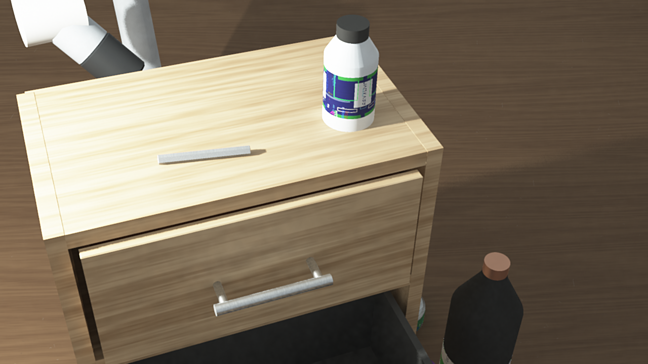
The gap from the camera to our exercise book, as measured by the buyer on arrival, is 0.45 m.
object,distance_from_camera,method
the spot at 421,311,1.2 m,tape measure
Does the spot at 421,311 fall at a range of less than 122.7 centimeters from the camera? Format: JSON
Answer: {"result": true}
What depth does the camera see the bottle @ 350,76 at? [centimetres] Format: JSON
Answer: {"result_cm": 72.2}
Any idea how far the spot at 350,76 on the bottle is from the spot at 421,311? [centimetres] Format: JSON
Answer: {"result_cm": 56.5}
